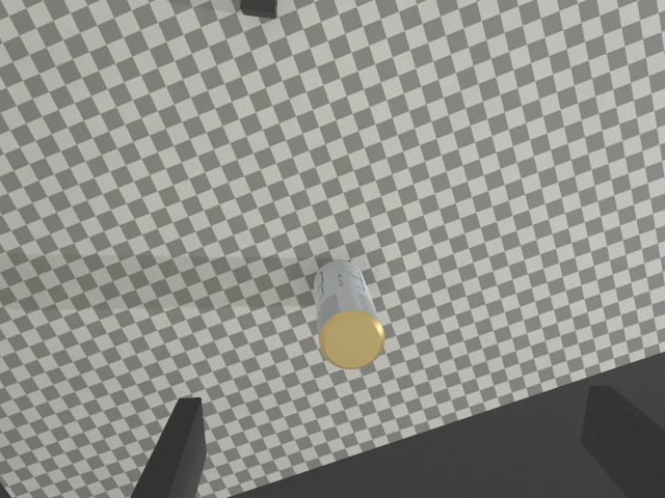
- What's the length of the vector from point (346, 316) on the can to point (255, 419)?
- ~25.2 cm
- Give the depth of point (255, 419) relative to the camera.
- ~54.5 cm
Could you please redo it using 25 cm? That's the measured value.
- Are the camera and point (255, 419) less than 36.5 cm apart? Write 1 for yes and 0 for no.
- 1
